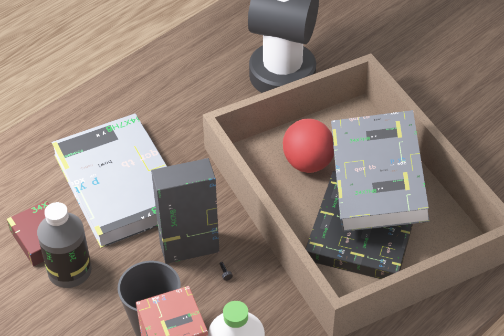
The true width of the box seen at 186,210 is 0.3 feet.
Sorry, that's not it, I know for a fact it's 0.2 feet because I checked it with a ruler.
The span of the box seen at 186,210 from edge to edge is 0.2 feet.
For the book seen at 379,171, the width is 0.3 feet.
